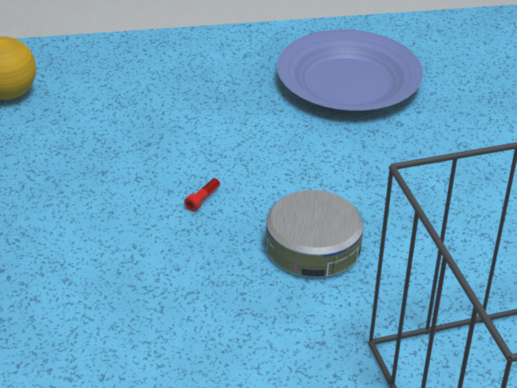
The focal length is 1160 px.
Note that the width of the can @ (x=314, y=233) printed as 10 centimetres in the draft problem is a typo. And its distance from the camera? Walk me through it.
Real size ≈ 8.3 cm
Endpoints: (266, 231), (362, 235)
Apparent size = √((362 − 266)² + (235 − 231)²) = 96 px
Depth = focal length × real size ÷ apparent size = 1160 × 8.3 ÷ 96 = 100.3 cm
